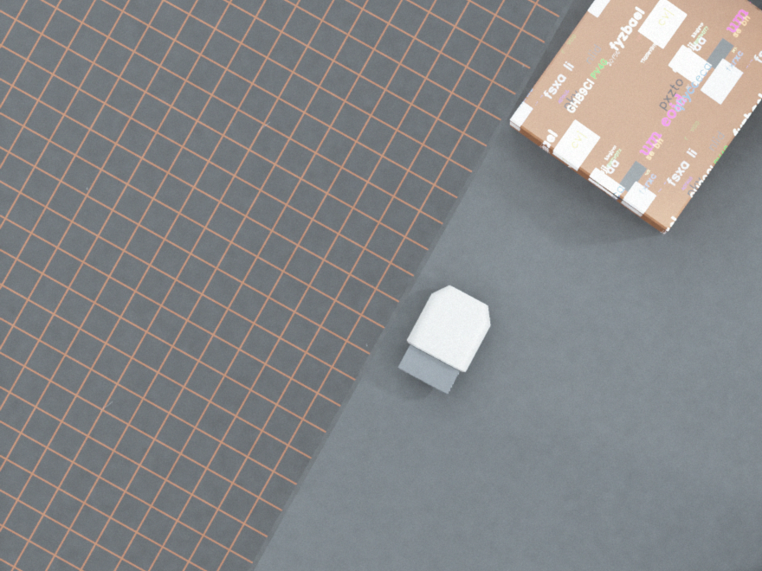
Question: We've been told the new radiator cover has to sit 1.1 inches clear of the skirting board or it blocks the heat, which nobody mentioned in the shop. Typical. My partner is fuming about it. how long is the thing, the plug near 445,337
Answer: 1.4 inches

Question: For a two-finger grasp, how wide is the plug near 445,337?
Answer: 1 inch

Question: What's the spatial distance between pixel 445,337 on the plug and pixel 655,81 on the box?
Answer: 4.9 inches

